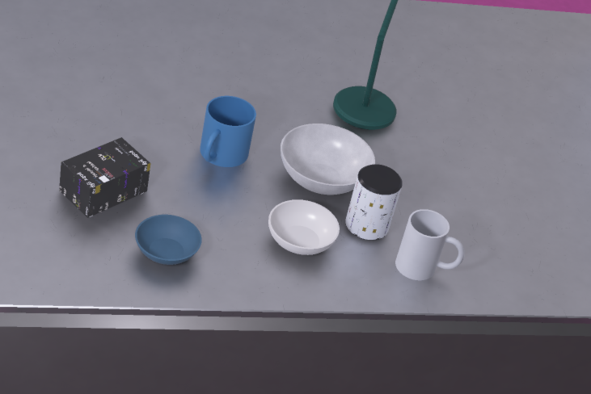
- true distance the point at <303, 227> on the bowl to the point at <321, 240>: 0.04 meters
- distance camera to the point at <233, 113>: 2.2 meters
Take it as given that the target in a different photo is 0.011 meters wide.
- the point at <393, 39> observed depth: 2.57 meters
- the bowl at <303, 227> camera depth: 2.09 meters
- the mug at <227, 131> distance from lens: 2.12 meters
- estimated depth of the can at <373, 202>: 2.04 meters
